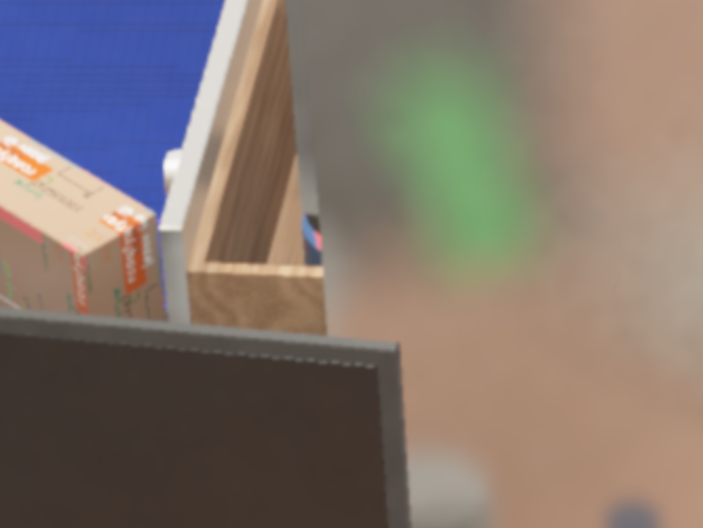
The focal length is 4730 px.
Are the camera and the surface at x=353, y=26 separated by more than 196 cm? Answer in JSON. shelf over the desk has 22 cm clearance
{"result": true}

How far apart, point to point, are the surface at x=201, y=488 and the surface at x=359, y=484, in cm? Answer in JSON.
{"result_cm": 8}

